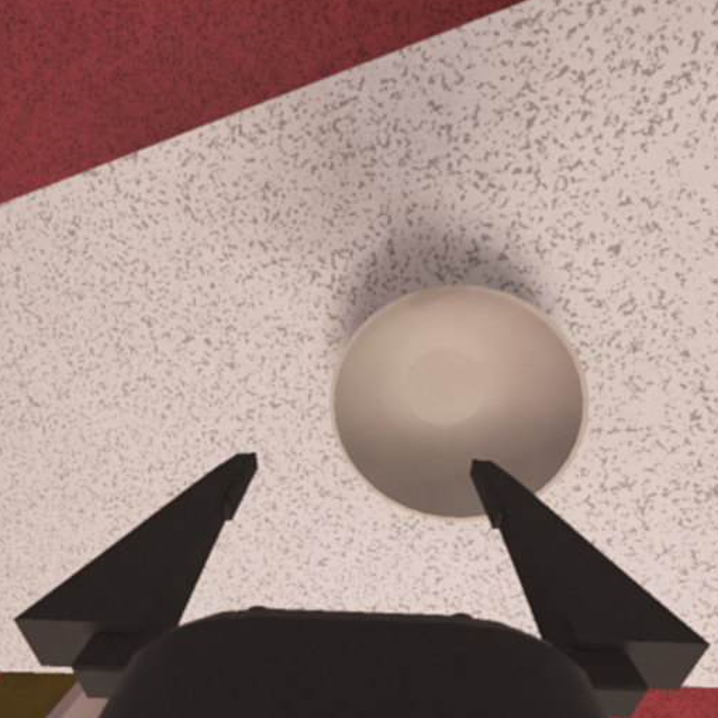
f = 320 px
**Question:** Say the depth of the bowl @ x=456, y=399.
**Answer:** Roughly 9.5 inches

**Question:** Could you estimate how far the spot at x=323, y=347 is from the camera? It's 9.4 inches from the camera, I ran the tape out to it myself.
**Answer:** 9.4 inches

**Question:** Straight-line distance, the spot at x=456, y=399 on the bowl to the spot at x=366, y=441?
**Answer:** Roughly 2.8 inches

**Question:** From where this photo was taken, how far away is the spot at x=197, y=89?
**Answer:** Roughly 40.7 inches

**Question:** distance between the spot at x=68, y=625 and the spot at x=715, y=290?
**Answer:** Roughly 12.2 inches

